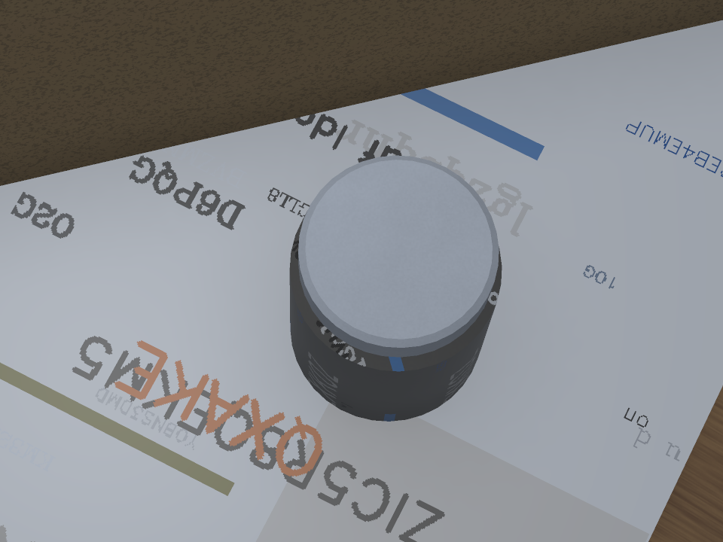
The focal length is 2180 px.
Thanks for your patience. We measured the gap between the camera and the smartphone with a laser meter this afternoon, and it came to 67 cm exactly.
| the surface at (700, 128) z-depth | 73 cm. |
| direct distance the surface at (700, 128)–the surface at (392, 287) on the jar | 17 cm. |
